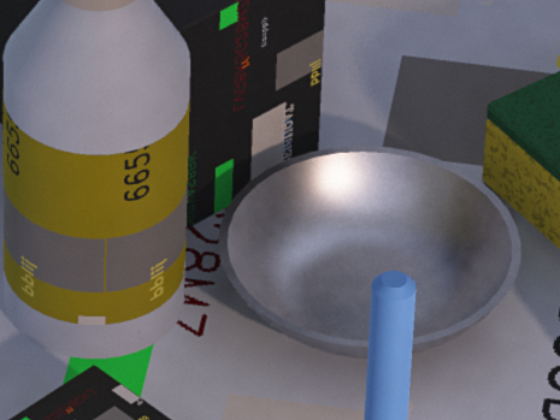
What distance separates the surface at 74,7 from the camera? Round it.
1.7 m

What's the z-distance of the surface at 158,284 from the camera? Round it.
1.8 m

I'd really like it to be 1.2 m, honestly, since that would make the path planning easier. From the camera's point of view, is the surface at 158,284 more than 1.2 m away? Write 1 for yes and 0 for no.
1

